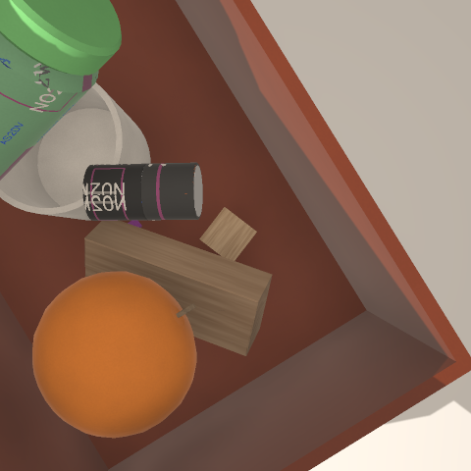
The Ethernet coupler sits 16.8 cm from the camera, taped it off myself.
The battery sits 27.4 cm from the camera.
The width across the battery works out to 2.5 cm.
